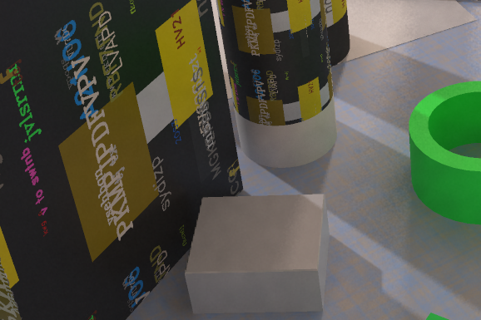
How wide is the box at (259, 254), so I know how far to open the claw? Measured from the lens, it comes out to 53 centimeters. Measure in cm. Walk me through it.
Depth = 53.0 cm (given)
Edge pixels: (189, 255), (327, 252)
Apparent size = sqrt((327 - 189)^2 + (255 - 252)^2) = 138 px
Focal length ≈ 1060 px
Real size = depth * apparent size / focal length = 53.0 * 138 / 1060 = 6.9 cm
